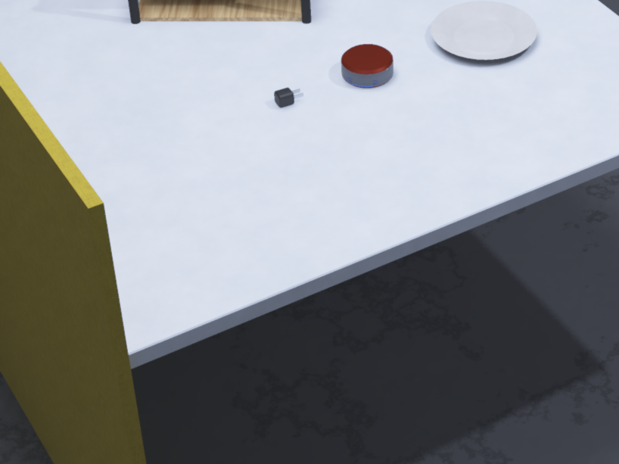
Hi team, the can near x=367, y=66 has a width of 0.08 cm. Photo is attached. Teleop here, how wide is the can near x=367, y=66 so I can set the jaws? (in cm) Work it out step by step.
0.08 cm can't be right, so I'll go by the picture.
Depth: about 262.4 cm
Edge pixels: (341, 66), (393, 66)
Span in the image = 393 - 341 = 52 px
Focal length: about 1620 px
True span = depth * span in the image / focal length = 262.4 * 52 / 1620 = 8.4 cm
